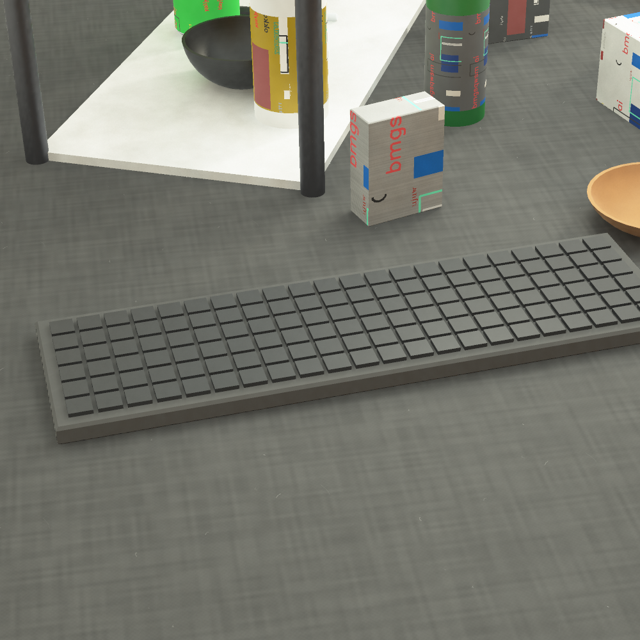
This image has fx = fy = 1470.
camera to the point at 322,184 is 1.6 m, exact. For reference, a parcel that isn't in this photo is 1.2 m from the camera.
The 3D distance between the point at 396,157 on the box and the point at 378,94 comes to 0.325 m.
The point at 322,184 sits 1.6 m from the camera.
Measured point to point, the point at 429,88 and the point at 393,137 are 0.254 m apart.
